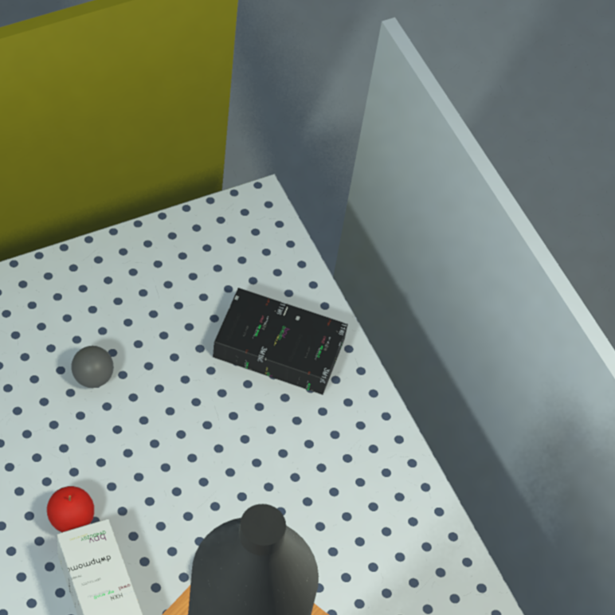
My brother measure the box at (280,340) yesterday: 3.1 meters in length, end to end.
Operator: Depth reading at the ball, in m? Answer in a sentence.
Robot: The camera is 2.16 meters from the ball.
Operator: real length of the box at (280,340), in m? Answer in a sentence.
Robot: 3.1 meters can't be right. It looks like about 0.16 meters.
